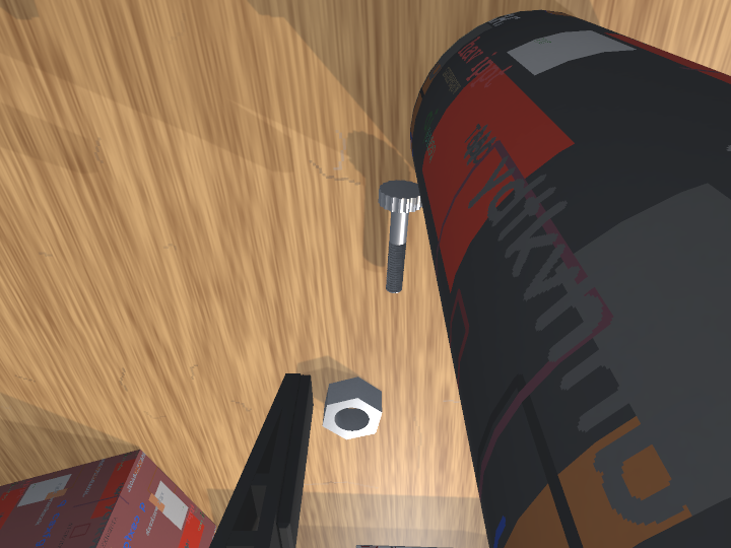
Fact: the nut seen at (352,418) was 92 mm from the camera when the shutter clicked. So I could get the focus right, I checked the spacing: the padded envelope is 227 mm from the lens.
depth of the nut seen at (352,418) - 92 mm
